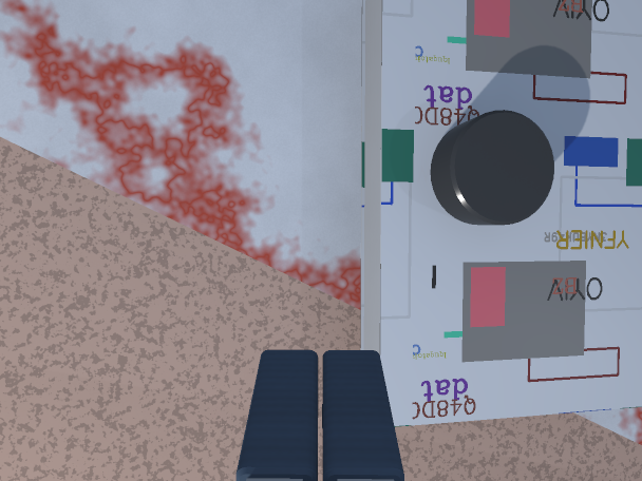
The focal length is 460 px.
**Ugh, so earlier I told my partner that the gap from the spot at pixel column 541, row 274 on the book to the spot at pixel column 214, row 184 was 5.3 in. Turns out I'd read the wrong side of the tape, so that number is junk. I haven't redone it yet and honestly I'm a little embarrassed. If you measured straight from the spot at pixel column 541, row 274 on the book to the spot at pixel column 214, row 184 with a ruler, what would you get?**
6.1 in.

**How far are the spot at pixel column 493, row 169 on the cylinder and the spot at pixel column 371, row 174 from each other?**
2.2 in.

